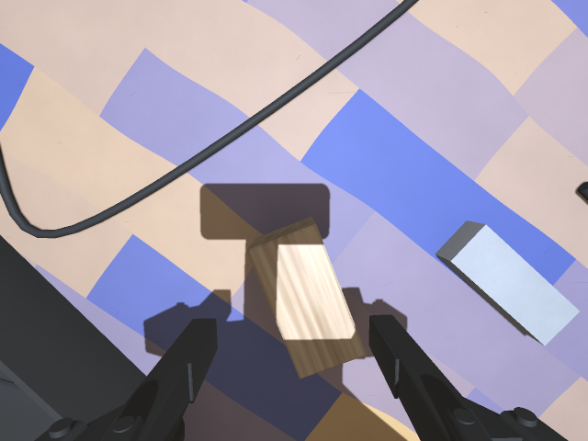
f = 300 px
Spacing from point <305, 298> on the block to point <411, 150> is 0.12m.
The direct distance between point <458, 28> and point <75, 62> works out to 0.248m.
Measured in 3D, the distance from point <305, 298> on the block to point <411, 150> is 0.12m.
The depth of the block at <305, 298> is 0.165m.
